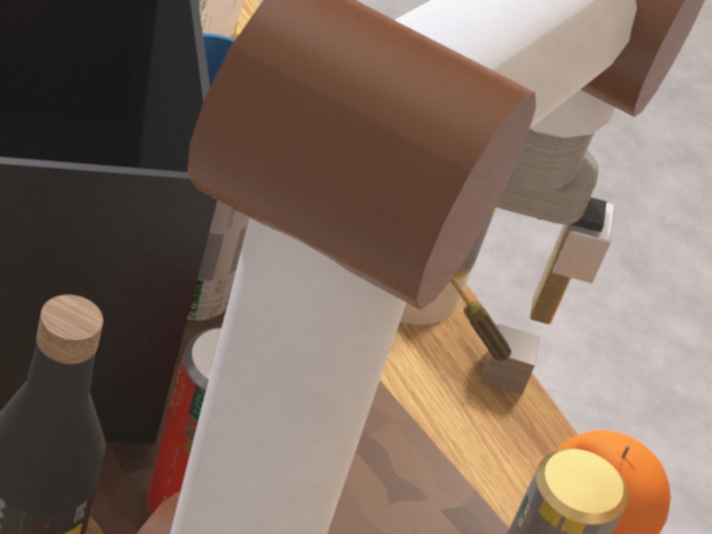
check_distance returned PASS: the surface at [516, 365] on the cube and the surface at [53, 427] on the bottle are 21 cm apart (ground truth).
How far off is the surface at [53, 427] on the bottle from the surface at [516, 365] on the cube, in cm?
It comes to 21 cm.
